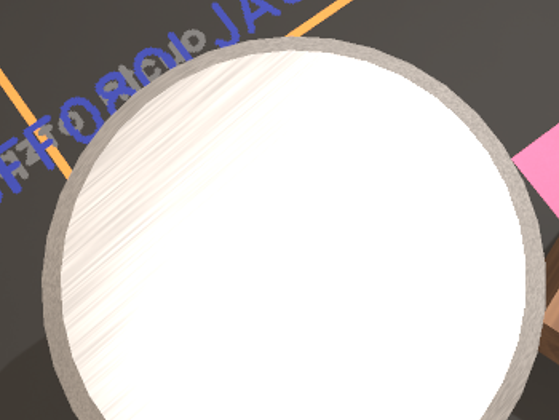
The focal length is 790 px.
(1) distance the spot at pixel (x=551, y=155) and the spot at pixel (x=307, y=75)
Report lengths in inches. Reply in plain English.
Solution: In the real scene, the spot at pixel (x=551, y=155) and the spot at pixel (x=307, y=75) are separated by 5.2 inches, point to point.
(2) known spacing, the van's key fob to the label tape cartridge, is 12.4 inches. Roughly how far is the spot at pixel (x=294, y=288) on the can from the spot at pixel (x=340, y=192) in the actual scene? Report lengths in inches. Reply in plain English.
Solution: The spot at pixel (x=294, y=288) on the can and the spot at pixel (x=340, y=192) are 0.6 inches apart.
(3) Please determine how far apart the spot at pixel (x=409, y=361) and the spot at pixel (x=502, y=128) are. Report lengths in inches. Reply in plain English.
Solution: The vector from the spot at pixel (x=409, y=361) to the spot at pixel (x=502, y=128) has a length of 5.3 inches.
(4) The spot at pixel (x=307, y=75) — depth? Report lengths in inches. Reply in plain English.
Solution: The spot at pixel (x=307, y=75) sits 4.6 inches from the camera.
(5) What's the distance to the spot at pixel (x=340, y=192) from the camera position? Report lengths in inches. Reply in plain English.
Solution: Along the camera's viewing axis, the spot at pixel (x=340, y=192) is 4.5 inches out.
